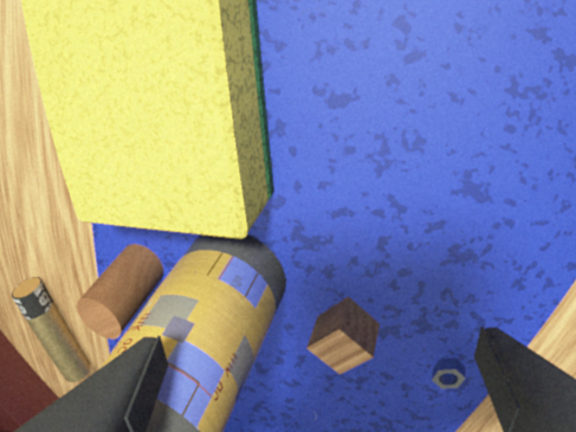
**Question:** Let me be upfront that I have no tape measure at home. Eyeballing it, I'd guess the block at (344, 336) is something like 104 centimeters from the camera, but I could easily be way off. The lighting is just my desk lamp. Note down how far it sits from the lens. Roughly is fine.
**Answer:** Somewhere near 17 centimeters.

